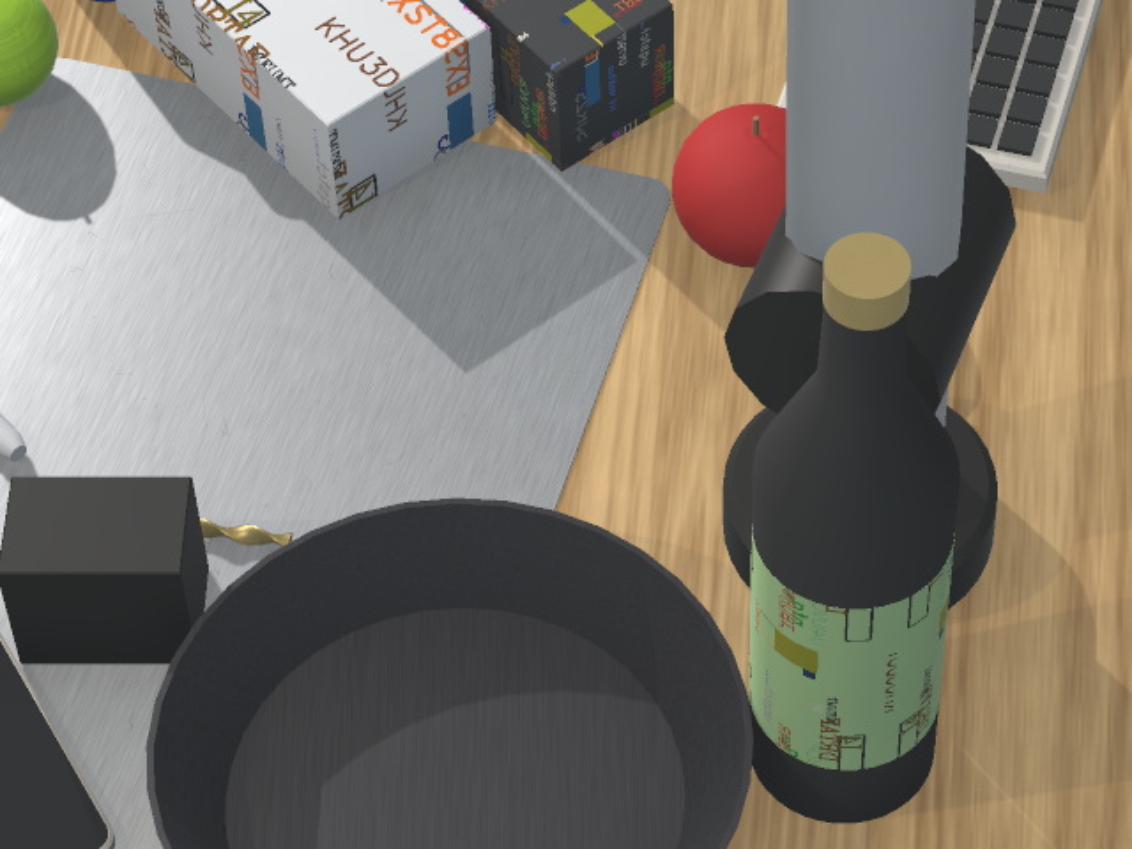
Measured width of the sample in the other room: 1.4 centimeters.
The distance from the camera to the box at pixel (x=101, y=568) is 146 centimeters.
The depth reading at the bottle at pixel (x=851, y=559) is 131 centimeters.
